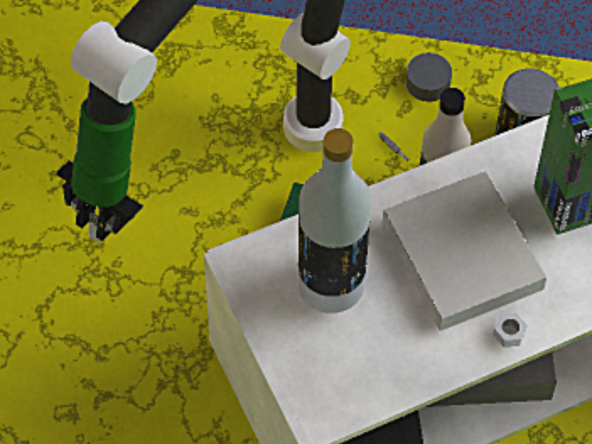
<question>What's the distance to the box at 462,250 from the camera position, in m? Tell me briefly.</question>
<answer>2.19 m.</answer>
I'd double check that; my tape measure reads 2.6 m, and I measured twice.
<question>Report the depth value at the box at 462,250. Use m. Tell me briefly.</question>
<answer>Based on your figure, 2.6 m.</answer>
